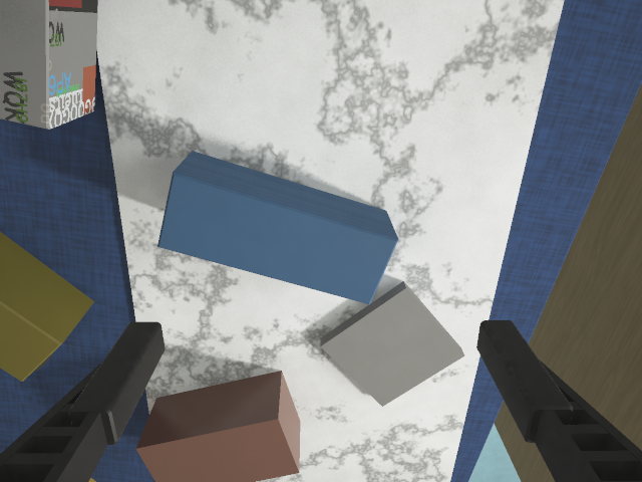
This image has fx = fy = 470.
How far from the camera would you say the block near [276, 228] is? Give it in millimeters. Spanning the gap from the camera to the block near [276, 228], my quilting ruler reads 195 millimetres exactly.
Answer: 195 millimetres
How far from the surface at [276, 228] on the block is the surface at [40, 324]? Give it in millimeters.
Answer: about 121 millimetres
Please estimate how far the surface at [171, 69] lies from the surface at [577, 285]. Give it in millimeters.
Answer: about 695 millimetres
